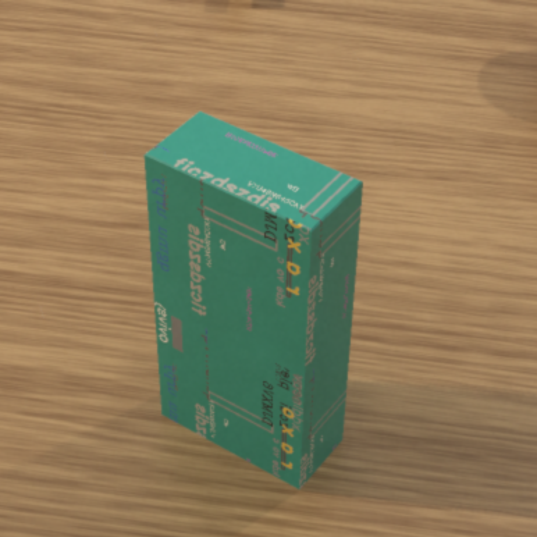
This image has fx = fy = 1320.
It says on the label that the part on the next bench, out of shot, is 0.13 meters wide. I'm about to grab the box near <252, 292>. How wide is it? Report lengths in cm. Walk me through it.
Depth: about 65.8 cm
Endpoints: (154, 292), (352, 308)
Span in pixels = sqrt((352 - 154)^2 + (308 - 292)^2) = 199 px
Real span = depth * span in pixels / focal length = 65.8 * 199 / 1320 = 9.9 cm
